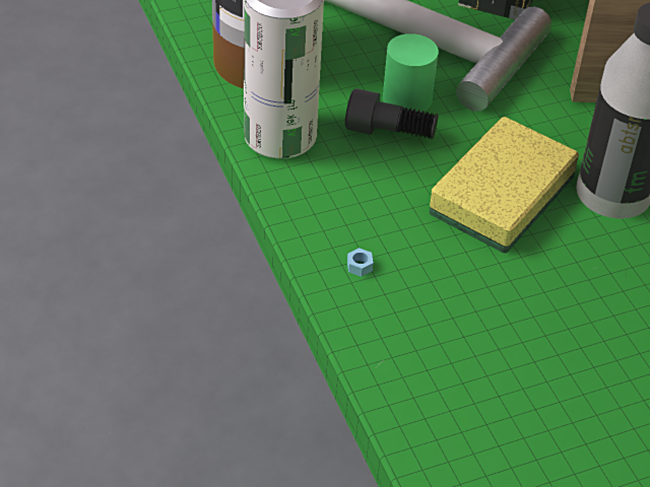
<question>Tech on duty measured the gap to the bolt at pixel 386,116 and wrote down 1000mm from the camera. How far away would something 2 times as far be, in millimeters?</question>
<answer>2000</answer>
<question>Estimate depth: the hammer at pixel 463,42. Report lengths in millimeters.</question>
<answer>1064</answer>
